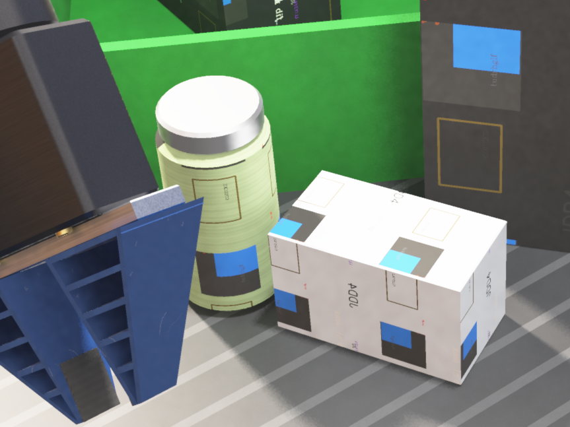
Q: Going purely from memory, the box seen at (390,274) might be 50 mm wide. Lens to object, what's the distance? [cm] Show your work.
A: True span ~ 9.4 cm
Endpoints: (364, 353), (408, 194)
Span in pixels = sqrt((408 - 364)**2 + (353 - 194)**2) = 165 px
Focal length ~ 1450 px
Depth = focal length * true span / span in pixels = 1450 * 9.4 / 165 = 82.6 cm
